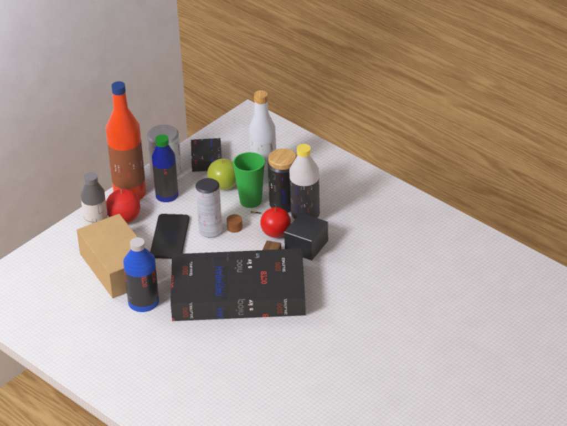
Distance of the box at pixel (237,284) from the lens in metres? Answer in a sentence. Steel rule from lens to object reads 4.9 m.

Along the camera's viewing axis, the box at pixel (237,284) is 4.9 m out.

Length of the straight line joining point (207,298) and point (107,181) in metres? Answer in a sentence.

The straight-line distance between point (207,298) and point (107,181) is 1.1 m.

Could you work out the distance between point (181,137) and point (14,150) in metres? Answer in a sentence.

The segment joining point (181,137) and point (14,150) has a length of 0.78 m.

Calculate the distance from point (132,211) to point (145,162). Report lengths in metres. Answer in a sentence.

The vector from point (132,211) to point (145,162) has a length of 0.8 m.

